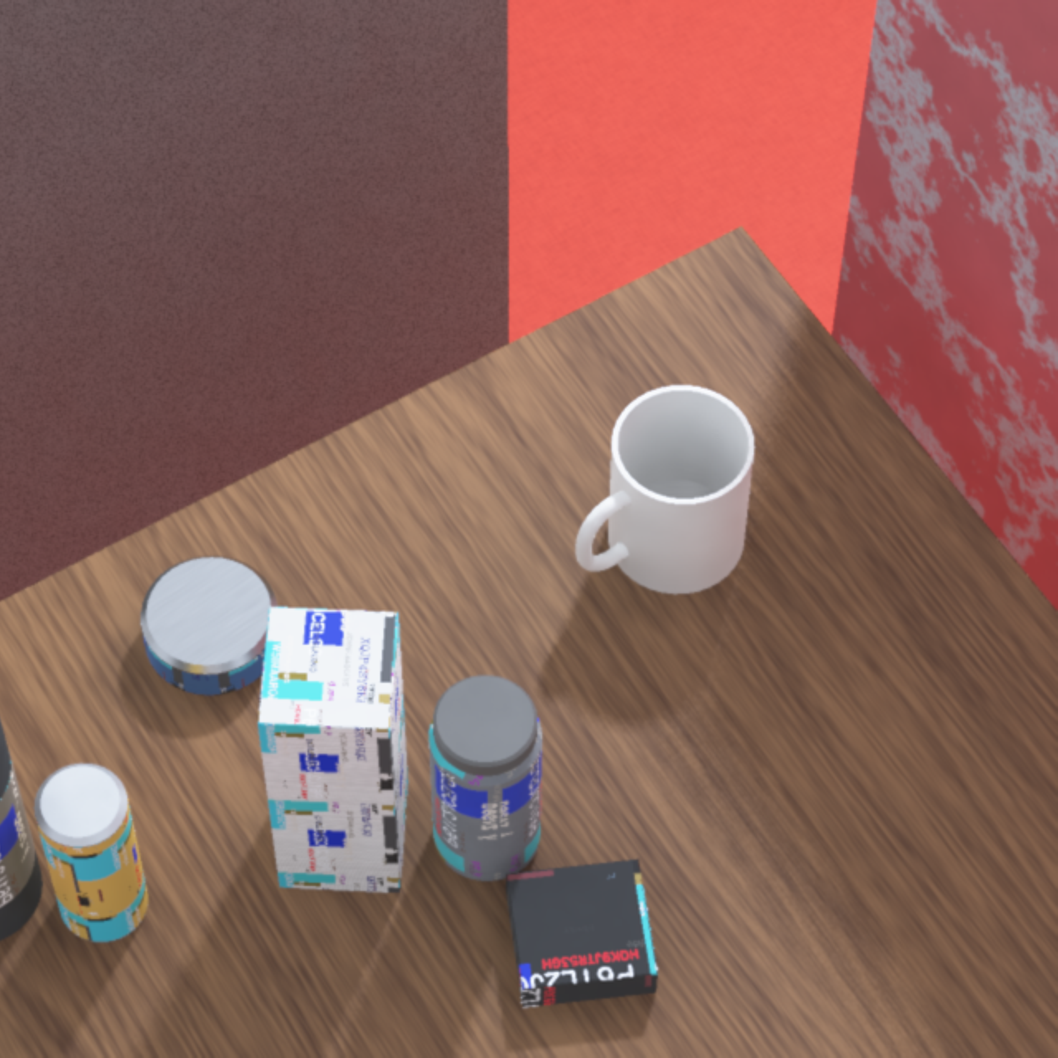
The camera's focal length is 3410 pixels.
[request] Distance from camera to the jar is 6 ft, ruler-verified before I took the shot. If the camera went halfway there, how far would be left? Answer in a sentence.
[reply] It works out to 3 ft.
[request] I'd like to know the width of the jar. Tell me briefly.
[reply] 0.2 ft
